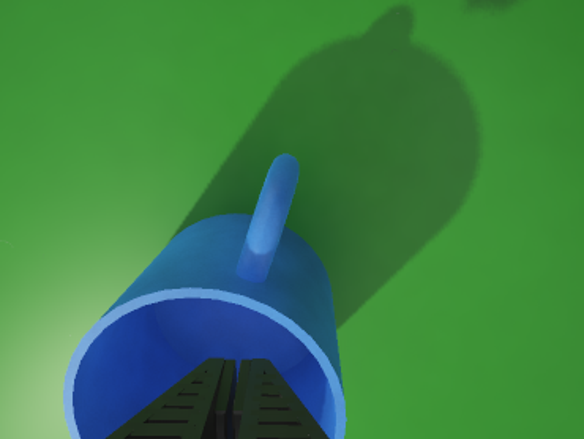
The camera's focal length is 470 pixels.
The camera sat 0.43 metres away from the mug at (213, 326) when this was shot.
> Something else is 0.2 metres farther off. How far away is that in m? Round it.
0.63 metres
